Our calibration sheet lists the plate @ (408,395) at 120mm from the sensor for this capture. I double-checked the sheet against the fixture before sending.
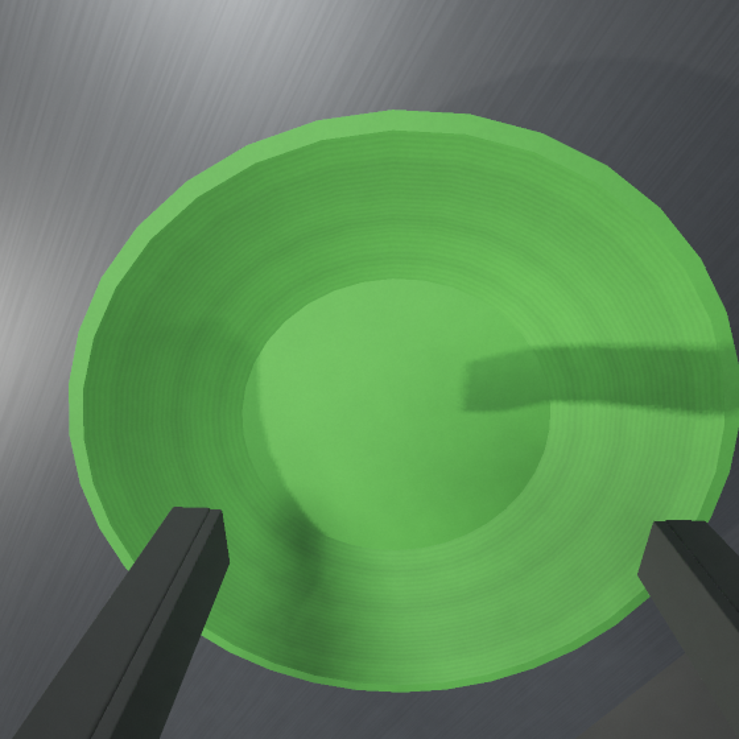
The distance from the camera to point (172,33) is 95mm.
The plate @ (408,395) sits 120mm from the camera.
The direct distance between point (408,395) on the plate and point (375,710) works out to 133mm.
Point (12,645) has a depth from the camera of 165mm.
